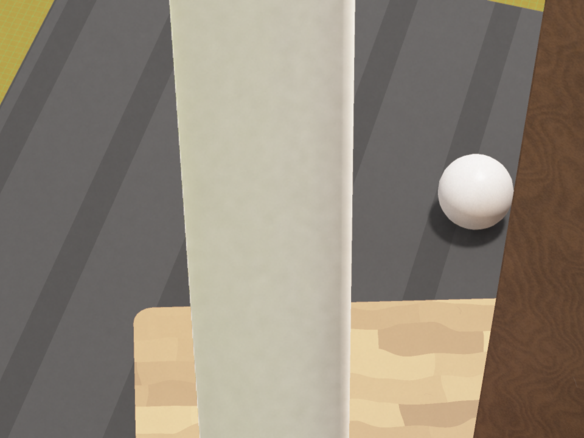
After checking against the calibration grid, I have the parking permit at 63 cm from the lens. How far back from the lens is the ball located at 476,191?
The ball located at 476,191 has a depth from the camera of 101.5 cm.
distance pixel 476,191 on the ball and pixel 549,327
The direct distance between pixel 476,191 on the ball and pixel 549,327 works out to 32.1 cm.
